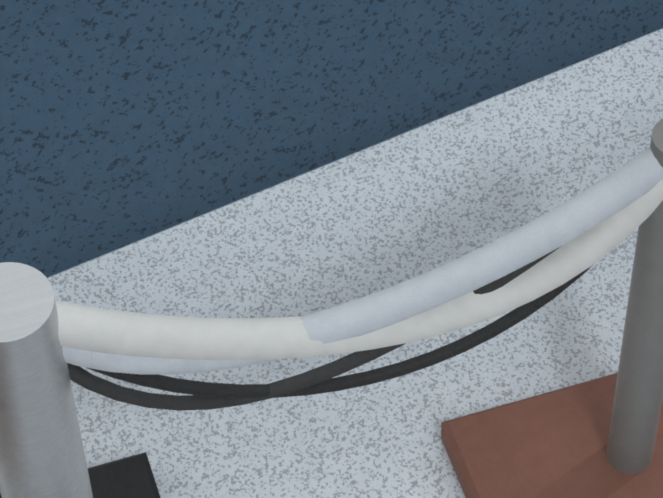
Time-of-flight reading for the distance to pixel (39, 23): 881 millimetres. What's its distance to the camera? 881 millimetres.
